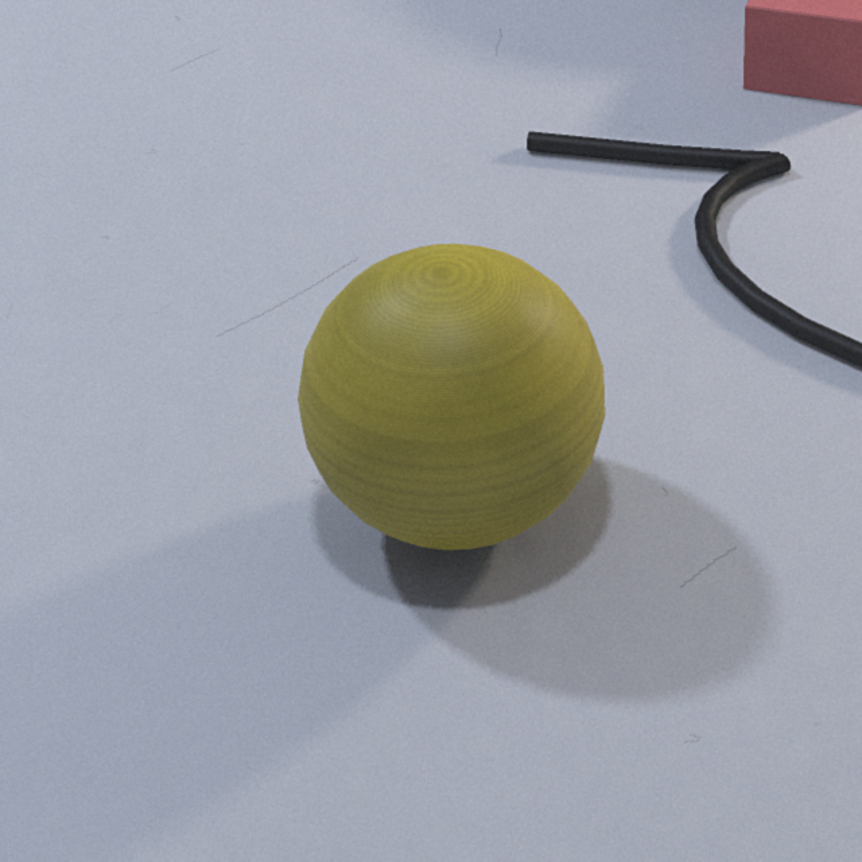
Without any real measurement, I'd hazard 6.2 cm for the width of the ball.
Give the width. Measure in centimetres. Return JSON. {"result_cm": 7.1}
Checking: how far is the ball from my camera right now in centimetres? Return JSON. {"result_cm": 47.3}
